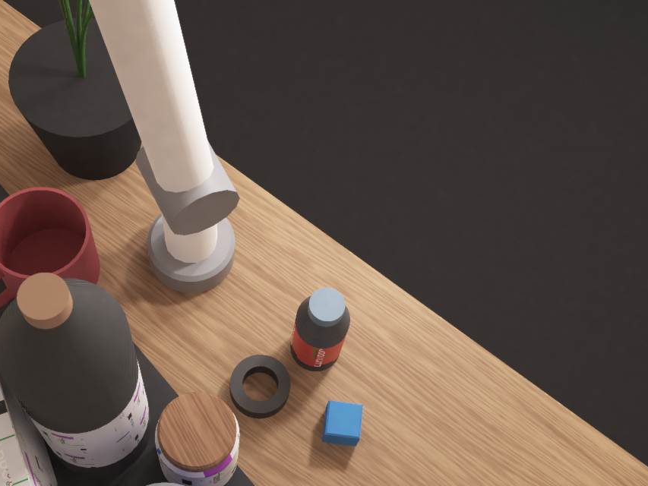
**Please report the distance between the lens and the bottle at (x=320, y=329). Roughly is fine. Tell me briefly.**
82 cm from the camera.

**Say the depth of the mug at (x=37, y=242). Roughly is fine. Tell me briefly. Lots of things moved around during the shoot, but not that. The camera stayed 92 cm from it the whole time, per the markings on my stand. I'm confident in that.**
That's 92 cm.

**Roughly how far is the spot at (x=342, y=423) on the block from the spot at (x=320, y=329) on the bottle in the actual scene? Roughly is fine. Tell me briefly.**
Straight line: 9 cm.

